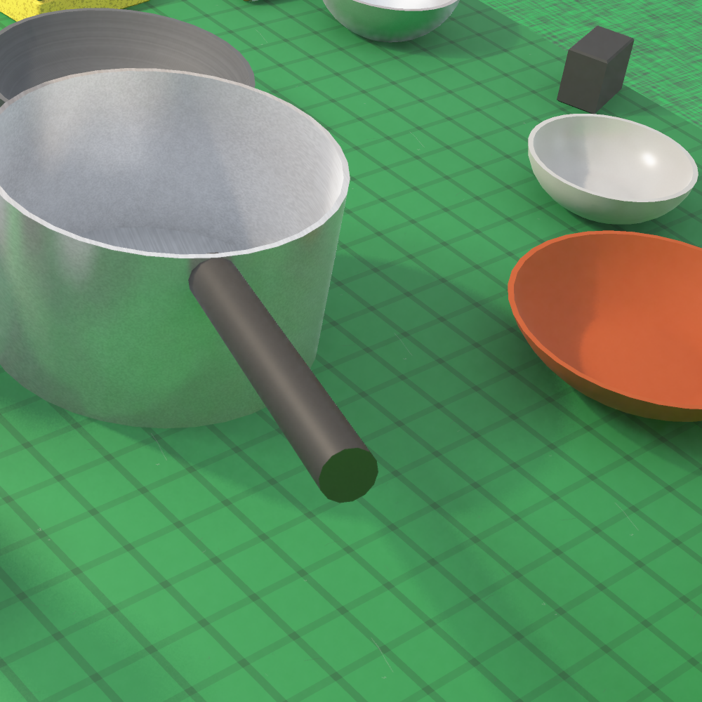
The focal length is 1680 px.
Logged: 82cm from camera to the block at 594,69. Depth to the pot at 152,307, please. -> around 55.9cm
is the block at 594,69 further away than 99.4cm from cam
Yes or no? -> no
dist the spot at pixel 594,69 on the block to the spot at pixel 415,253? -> around 17.4cm
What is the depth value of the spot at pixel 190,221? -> around 68.7cm
